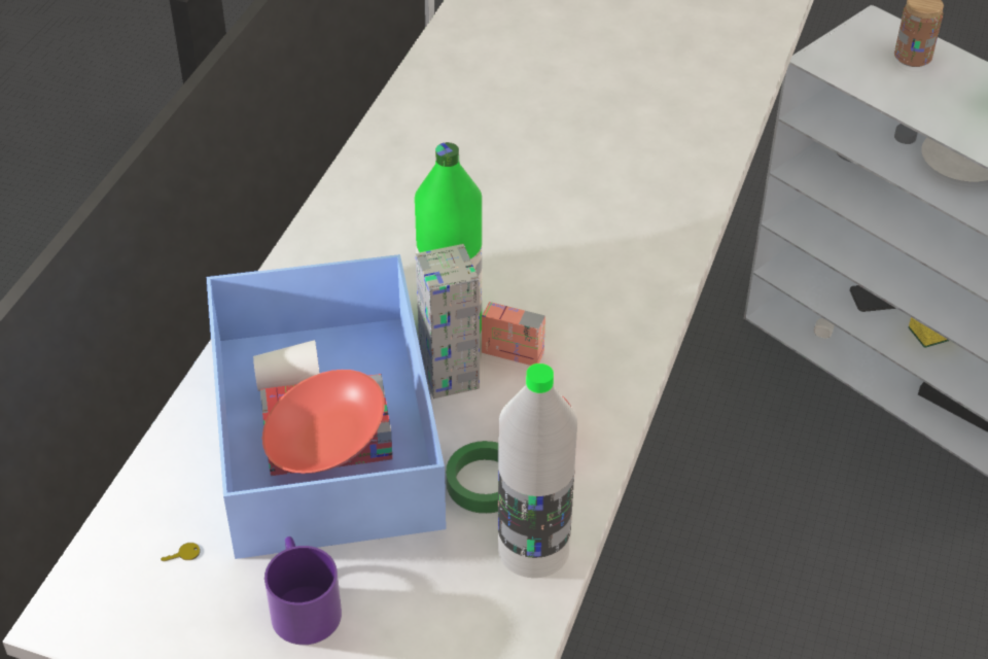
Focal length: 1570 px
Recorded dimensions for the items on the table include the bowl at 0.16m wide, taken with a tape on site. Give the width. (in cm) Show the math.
True size ~ 16.0 cm (from the question)
There's nothing to calculate: the width is 16.0 cm.
